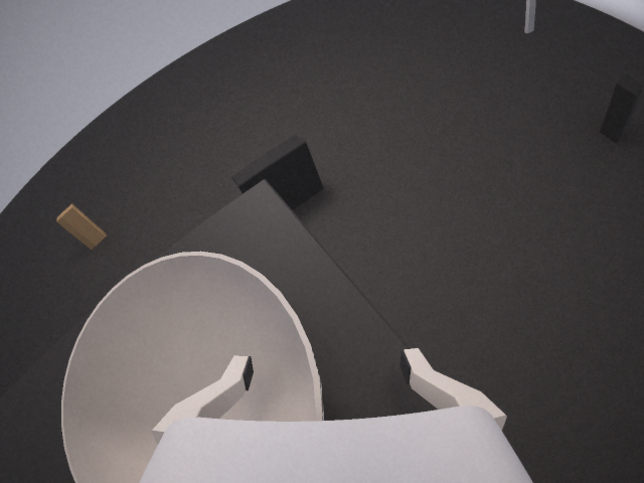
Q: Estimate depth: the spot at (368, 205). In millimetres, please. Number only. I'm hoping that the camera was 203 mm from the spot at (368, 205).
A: 1379
